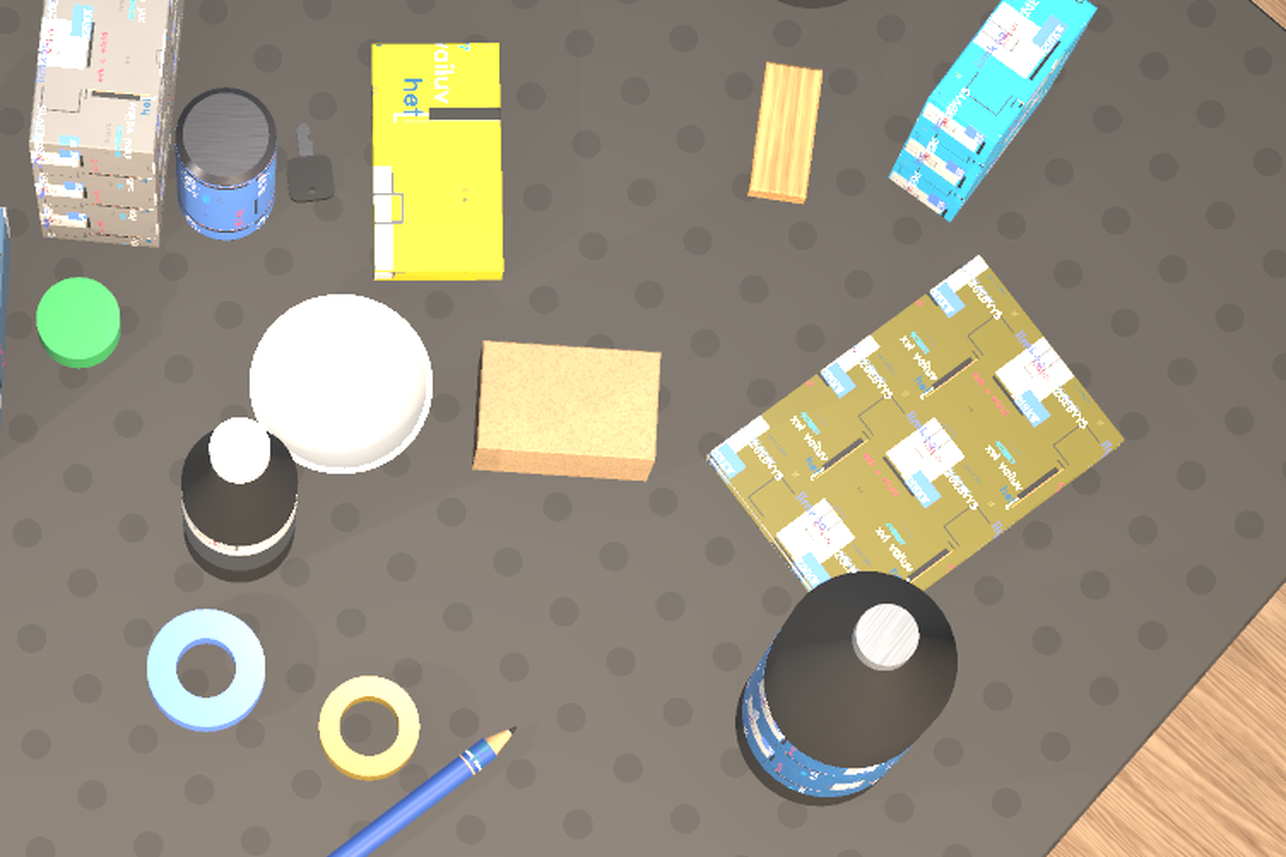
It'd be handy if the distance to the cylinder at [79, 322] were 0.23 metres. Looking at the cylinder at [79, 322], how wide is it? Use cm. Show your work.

Distance ≈ 287.7 cm
Edges: (36, 322), (120, 322)
Span in pixels = 120 - 36 = 84 px
Focal length ≈ 5350 px
Physical span = distance · span in pixels / focal length = 287.7 · 84 / 5350 = 4.5 cm
